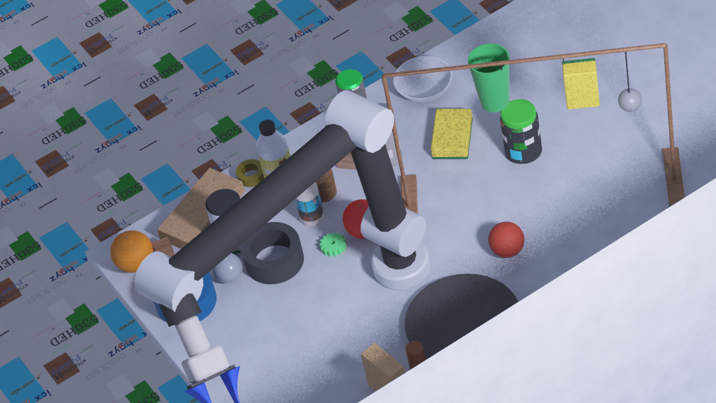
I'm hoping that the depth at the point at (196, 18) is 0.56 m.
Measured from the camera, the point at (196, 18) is 6.22 m away.
